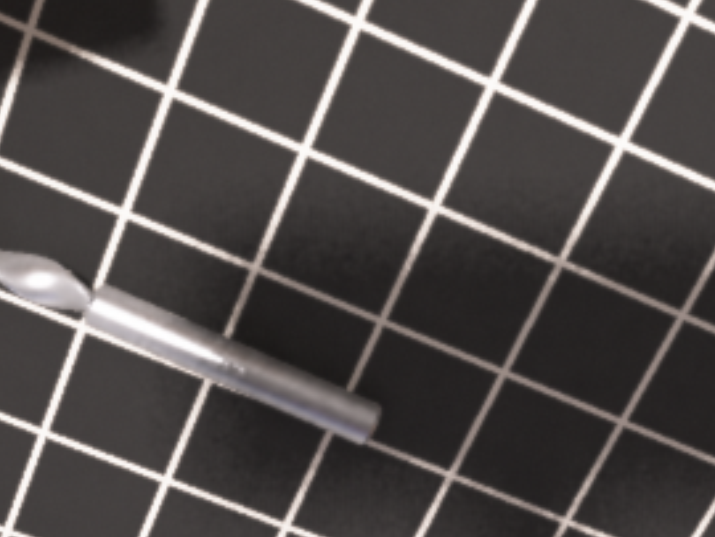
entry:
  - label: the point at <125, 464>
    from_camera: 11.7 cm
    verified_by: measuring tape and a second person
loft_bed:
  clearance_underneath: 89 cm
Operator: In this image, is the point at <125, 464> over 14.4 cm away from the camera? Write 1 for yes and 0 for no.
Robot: 0
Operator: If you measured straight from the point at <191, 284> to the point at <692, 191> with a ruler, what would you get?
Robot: 4 cm.
